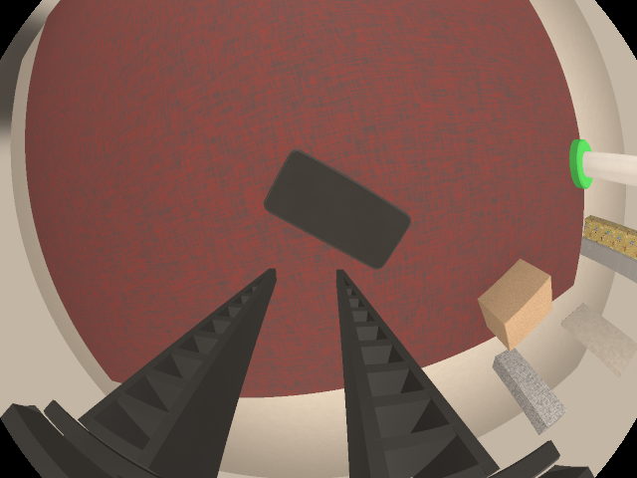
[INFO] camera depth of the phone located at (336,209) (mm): 222
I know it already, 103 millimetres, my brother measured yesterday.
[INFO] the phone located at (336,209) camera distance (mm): 103
